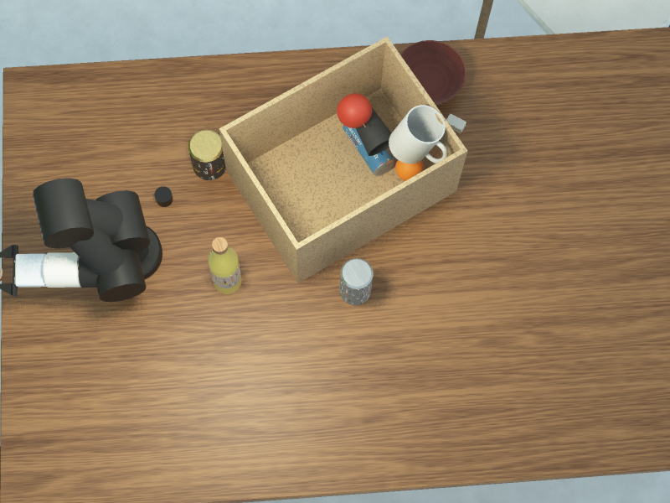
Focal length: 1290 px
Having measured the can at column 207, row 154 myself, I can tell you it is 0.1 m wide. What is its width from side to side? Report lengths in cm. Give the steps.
Actual size ≈ 10.0 cm (from the question)
So the width is 10.0 cm.
